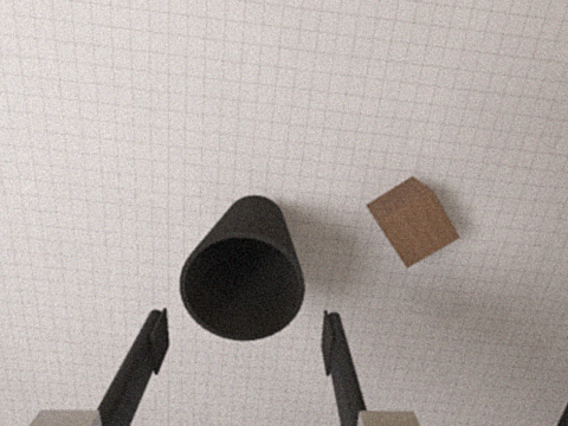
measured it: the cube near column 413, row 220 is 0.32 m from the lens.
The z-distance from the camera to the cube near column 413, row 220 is 0.32 m.
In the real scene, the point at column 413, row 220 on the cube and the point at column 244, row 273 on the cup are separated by 0.163 m, point to point.
